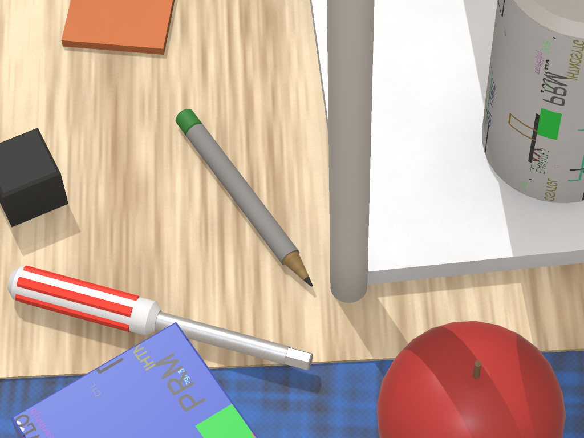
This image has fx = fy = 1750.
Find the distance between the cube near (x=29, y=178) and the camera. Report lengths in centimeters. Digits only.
73.9

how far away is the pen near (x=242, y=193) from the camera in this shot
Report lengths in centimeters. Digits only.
75.4

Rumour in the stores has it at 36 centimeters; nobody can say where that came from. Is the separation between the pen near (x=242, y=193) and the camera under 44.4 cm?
no

